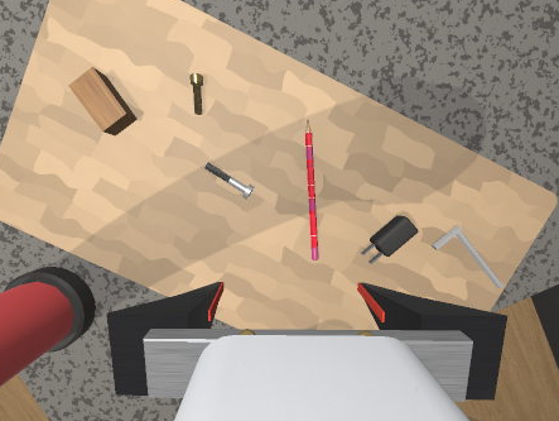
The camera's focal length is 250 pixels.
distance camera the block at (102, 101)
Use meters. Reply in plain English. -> Close to 0.227 m.
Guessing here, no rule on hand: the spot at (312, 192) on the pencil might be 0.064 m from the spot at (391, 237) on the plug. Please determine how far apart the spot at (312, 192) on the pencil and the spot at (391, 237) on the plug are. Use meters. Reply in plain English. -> Roughly 0.09 m.
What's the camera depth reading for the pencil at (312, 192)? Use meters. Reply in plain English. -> 0.26 m, roughly.
